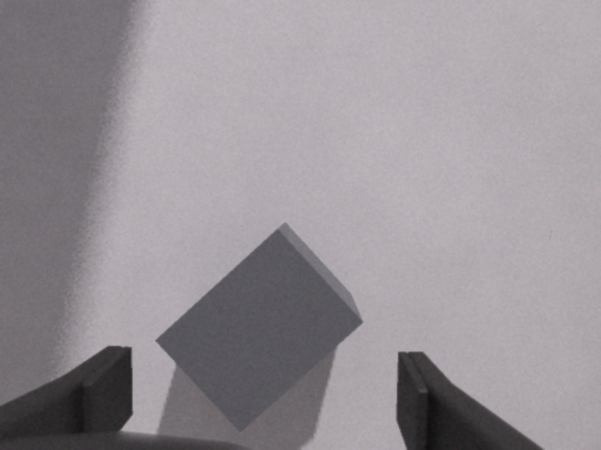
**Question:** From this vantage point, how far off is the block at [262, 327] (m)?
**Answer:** 0.161

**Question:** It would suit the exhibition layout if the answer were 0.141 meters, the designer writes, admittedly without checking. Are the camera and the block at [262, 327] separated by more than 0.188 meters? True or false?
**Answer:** False

